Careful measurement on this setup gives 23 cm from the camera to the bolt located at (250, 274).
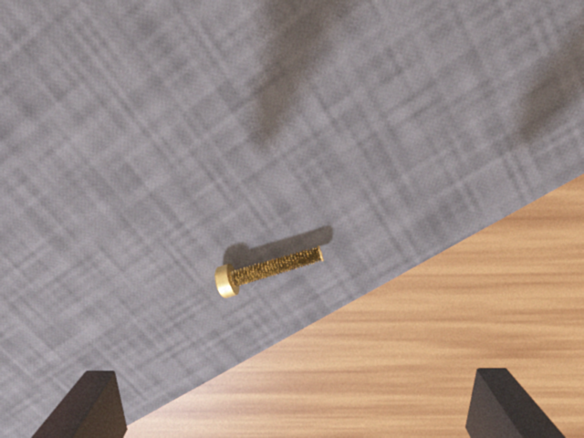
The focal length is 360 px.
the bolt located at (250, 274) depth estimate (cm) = 23
